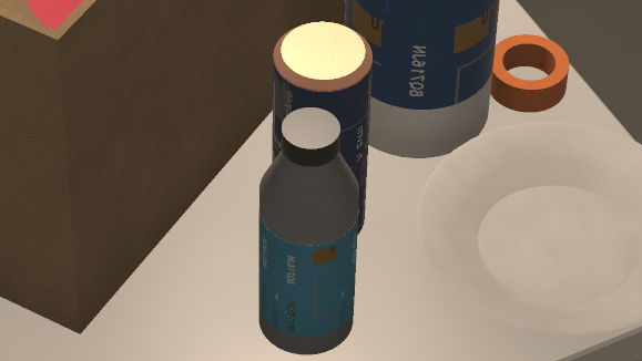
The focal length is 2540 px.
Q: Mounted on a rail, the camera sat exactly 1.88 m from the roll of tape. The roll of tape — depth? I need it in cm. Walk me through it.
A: Distance = 188.0 cm (given)
No estimate is needed, so the answer is 188.0 cm.
